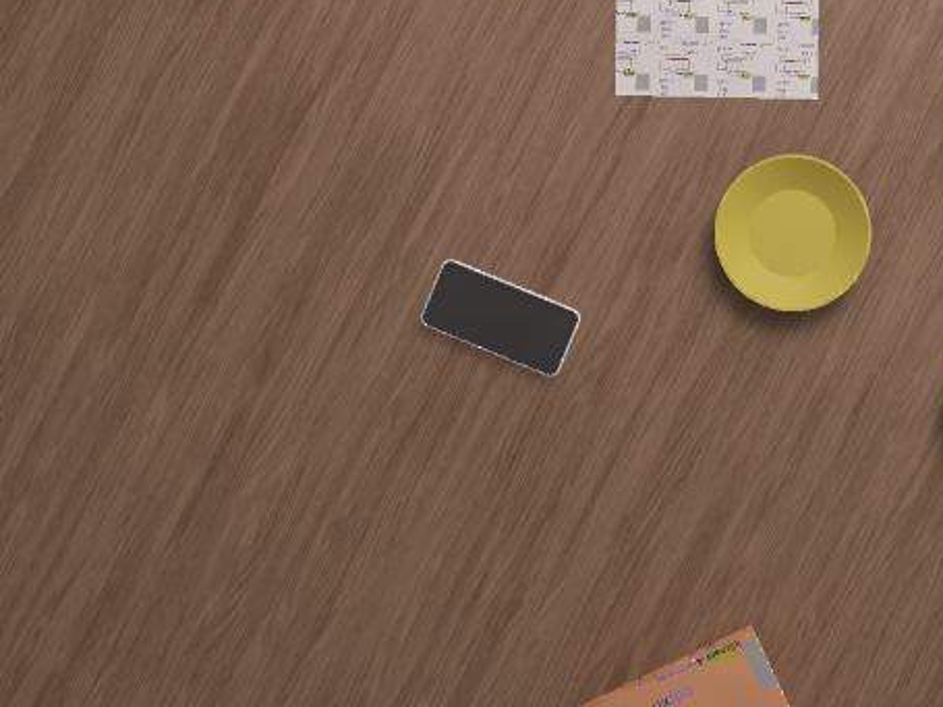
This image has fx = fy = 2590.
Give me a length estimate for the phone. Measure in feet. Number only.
0.5
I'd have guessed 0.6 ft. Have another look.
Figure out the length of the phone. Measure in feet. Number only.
0.5
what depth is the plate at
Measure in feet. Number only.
8.8
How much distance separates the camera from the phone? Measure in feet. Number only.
8.8
